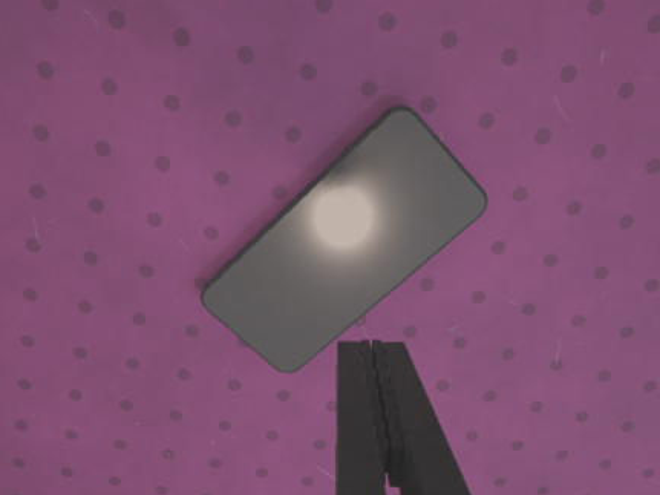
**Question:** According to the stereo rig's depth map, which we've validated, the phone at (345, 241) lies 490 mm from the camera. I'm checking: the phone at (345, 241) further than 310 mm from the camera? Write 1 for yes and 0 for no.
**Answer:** 1

